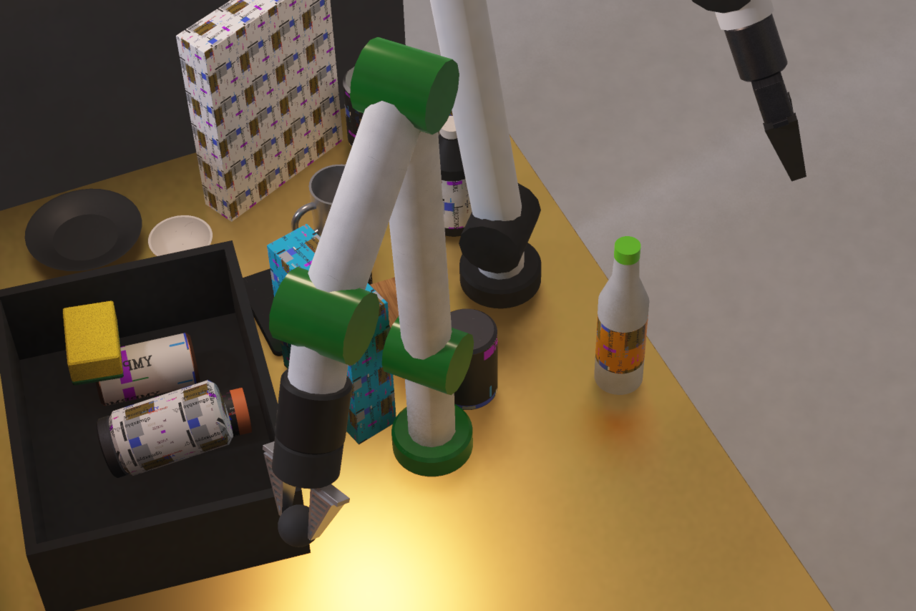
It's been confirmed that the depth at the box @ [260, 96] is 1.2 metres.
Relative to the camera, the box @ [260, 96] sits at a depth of 1.2 metres.
